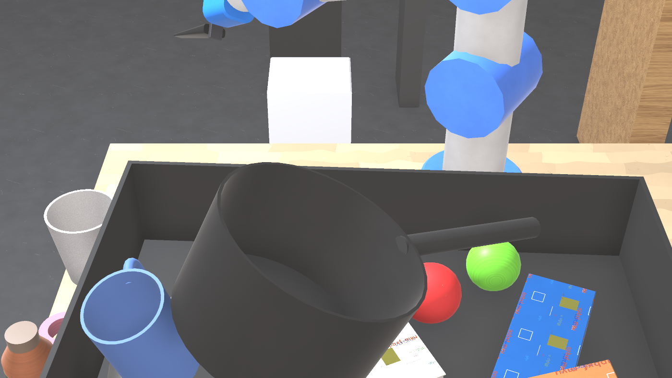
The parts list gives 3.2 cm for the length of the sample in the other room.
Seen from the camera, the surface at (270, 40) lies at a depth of 272 cm.
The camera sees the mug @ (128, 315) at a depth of 81.8 cm.
